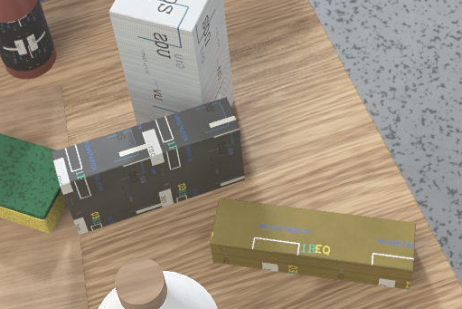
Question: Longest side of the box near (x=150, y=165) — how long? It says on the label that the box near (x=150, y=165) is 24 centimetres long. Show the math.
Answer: Real size: about 24.0 cm (your figure)
So the length is 24.0 cm.
